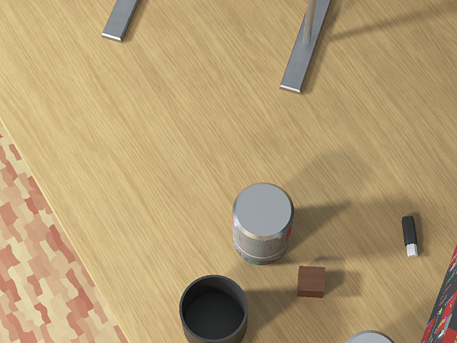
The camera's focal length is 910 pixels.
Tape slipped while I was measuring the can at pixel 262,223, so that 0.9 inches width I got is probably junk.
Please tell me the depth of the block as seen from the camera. 44.4 inches
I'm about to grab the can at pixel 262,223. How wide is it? 2.8 inches
